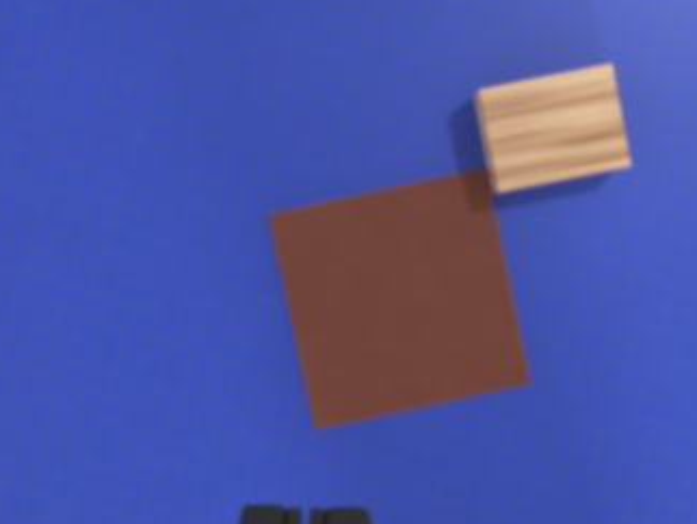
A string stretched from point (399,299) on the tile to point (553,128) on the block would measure 0.08 meters.
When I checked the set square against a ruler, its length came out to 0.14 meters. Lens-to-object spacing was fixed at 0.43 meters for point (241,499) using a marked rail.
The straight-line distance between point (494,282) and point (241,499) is 0.12 meters.
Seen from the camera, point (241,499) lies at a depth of 0.43 meters.
